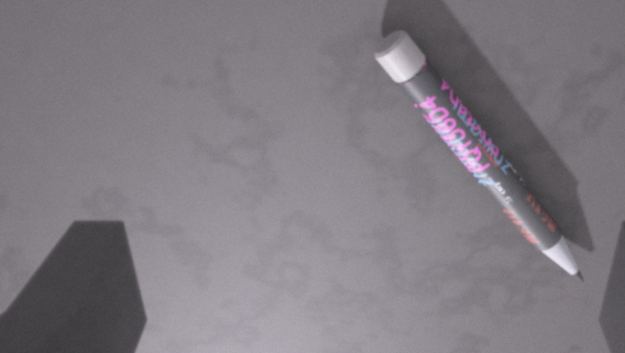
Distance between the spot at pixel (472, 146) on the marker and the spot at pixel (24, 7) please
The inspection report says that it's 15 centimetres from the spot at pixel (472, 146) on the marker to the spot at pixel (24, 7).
15 centimetres
